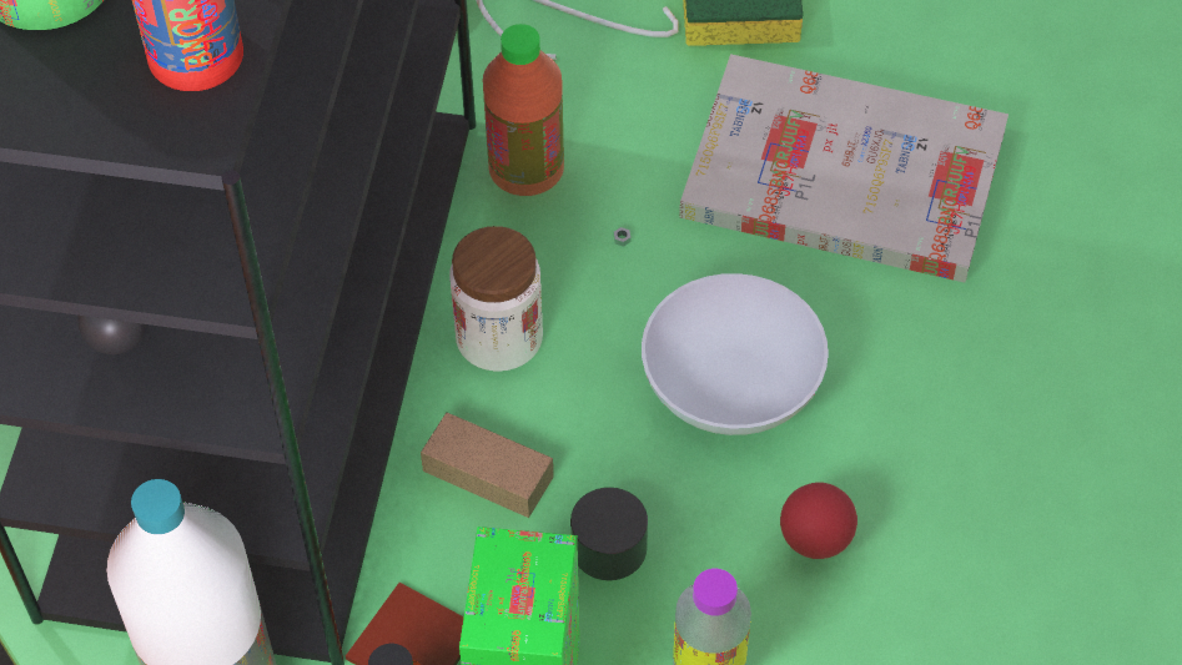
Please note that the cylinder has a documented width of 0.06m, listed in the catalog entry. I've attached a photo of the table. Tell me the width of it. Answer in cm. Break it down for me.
Actual span ≈ 6.0 cm (given)
Answer: 6.0 cm
